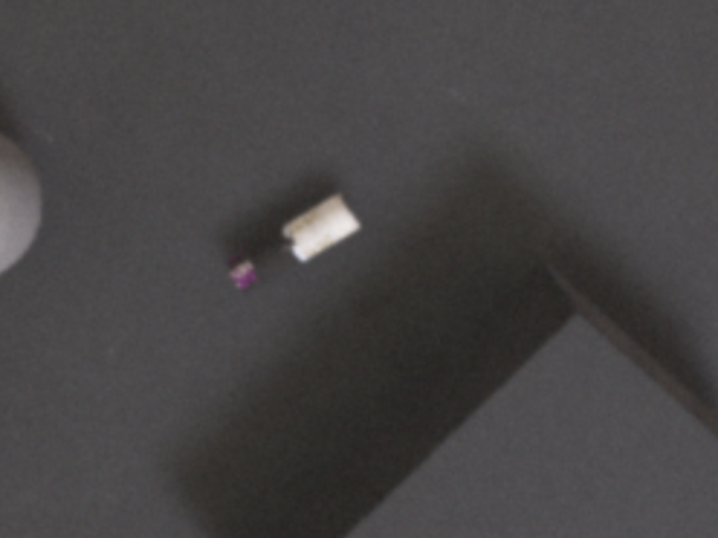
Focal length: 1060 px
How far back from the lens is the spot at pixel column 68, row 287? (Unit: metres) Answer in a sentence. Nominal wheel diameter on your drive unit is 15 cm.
The spot at pixel column 68, row 287 sits 0.405 m from the camera.
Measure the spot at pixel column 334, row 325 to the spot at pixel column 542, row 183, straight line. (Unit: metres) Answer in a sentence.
The vector from the spot at pixel column 334, row 325 to the spot at pixel column 542, row 183 has a length of 0.097 m.
